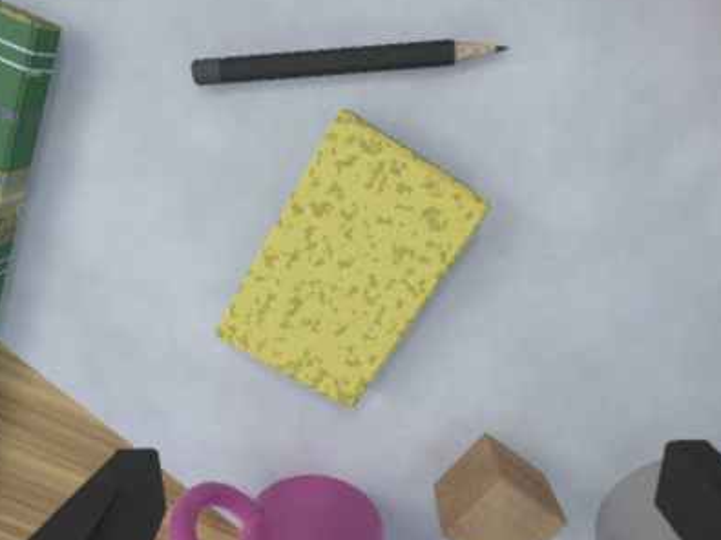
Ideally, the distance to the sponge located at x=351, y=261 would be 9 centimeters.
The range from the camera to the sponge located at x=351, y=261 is 22 centimeters.
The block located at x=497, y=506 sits 24 centimeters from the camera.
